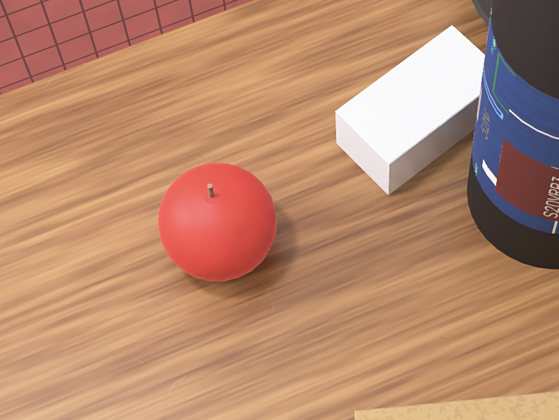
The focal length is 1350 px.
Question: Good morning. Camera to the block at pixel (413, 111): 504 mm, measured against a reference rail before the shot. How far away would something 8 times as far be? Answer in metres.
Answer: 4.032 metres

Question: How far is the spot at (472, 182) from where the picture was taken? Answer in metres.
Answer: 0.494 metres

